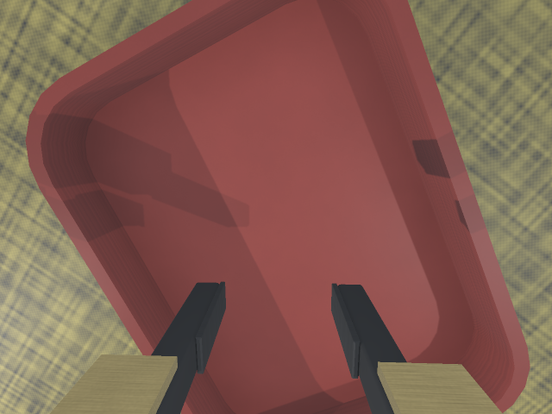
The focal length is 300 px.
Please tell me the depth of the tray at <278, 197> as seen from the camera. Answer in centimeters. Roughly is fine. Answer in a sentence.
It's about 19 cm away.
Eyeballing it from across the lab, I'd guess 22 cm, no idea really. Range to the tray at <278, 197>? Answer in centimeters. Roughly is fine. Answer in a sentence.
The tray at <278, 197> sits about 19 cm away.
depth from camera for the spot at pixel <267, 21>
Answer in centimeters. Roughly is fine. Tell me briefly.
Somewhere near 17 cm.
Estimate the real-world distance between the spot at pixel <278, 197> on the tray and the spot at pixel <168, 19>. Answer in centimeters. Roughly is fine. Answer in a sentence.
That's roughly 11 cm.
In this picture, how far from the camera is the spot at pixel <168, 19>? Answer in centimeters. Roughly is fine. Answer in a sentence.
The camera is 14 cm from the spot at pixel <168, 19>.
